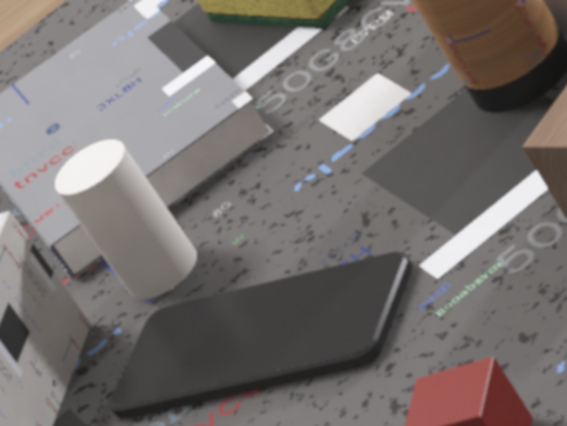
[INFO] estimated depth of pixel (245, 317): 1.49 m
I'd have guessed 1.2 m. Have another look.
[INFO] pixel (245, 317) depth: 1.49 m
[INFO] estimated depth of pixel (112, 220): 1.54 m
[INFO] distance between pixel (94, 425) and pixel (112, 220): 0.1 m
